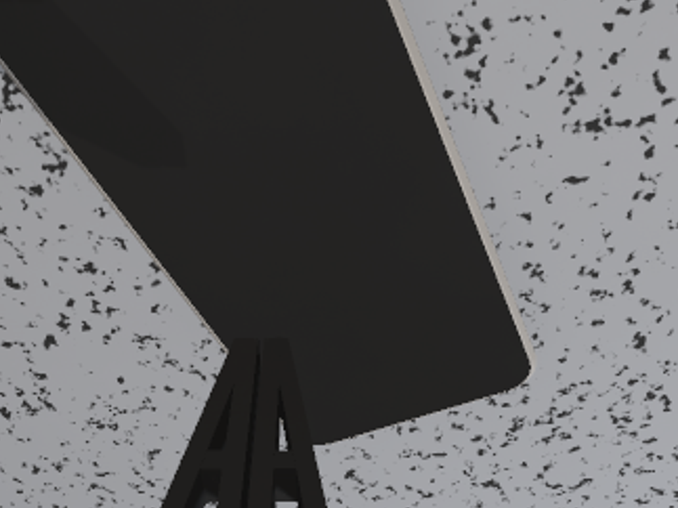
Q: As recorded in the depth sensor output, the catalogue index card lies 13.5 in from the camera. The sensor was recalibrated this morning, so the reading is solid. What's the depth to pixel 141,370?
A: That's 7.3 in.
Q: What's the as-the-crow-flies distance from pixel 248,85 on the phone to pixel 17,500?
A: Just about 7.1 in.
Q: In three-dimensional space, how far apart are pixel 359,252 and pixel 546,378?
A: It's about 3 in.
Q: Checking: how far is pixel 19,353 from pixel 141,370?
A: Close to 1.4 in.
